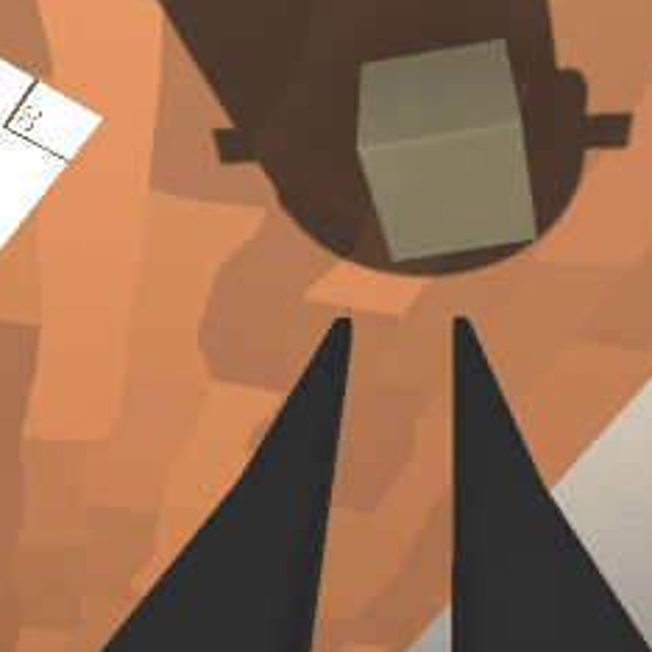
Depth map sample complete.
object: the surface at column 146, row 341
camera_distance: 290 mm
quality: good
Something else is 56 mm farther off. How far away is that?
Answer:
Going by the figure you gave, it's 346 mm.
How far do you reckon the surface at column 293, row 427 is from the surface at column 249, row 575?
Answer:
I get 24 mm.
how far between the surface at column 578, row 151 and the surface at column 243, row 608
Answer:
Straight line: 157 mm.
